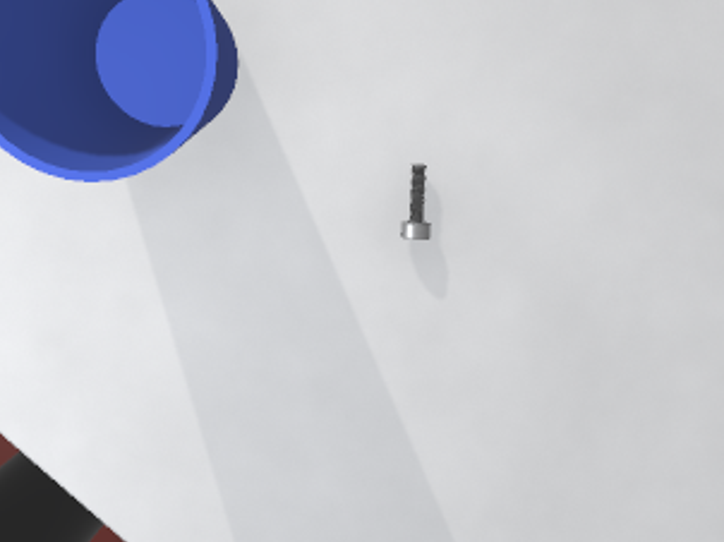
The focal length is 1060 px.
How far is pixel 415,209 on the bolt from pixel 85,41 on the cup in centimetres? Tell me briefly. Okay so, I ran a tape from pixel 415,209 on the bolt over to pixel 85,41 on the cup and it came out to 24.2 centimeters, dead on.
I get 24.2 centimeters.
